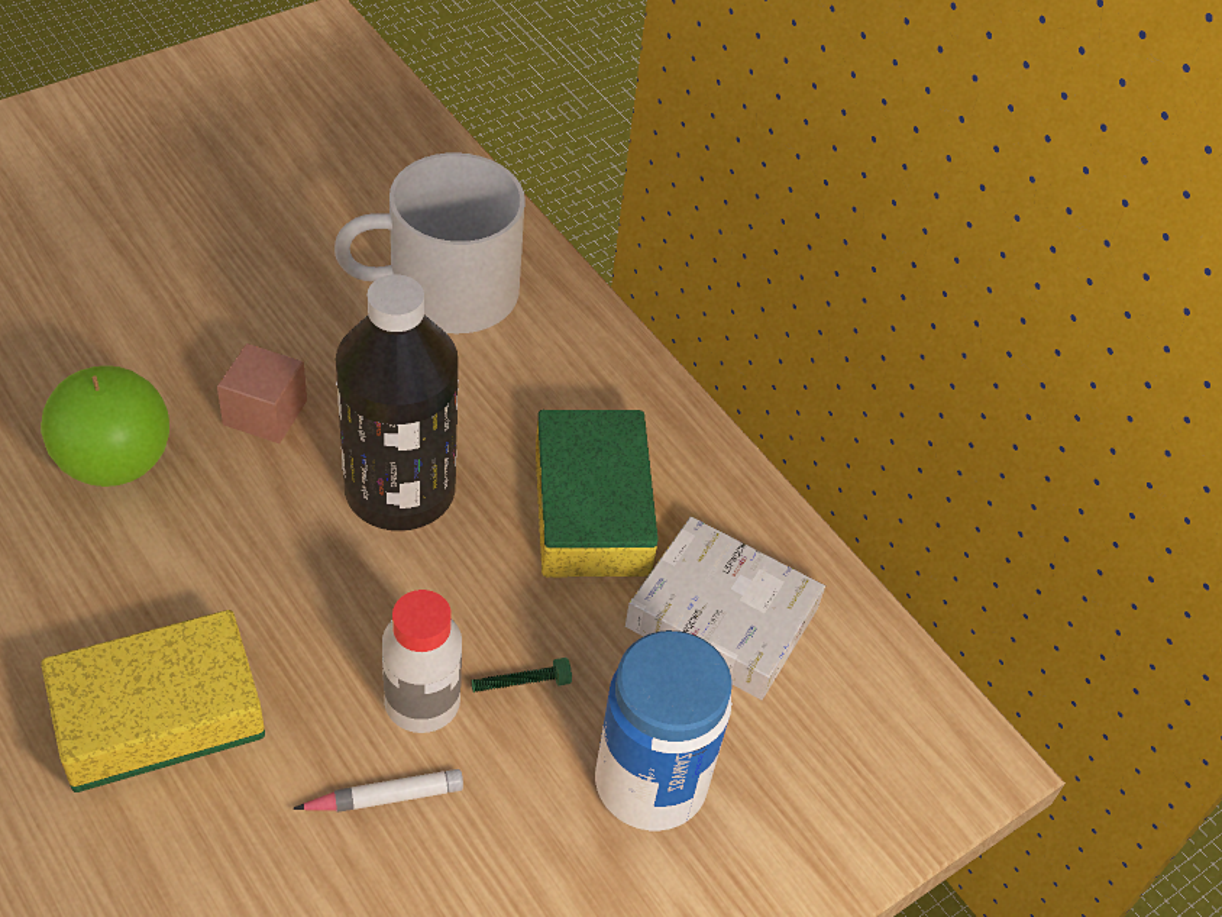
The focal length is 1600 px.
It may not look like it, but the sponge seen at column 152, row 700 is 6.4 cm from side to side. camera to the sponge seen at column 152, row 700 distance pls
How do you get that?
True span ≈ 6.4 cm (your figure)
Endpoints: (134, 635), (169, 765)
Apparent span = √((169 − 134)² + (765 − 635)²) = 135 px
Depth = focal length × true span / apparent span = 1600 × 6.4 / 135 = 75.9 cm
